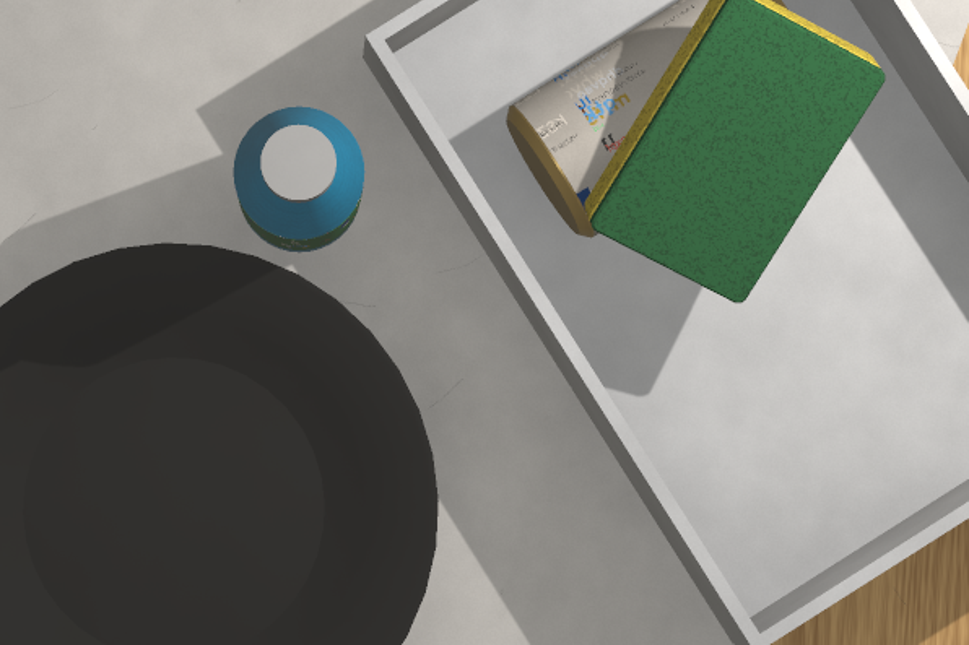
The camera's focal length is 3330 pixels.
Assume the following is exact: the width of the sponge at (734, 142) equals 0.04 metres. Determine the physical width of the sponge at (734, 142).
It's 0.04 metres.
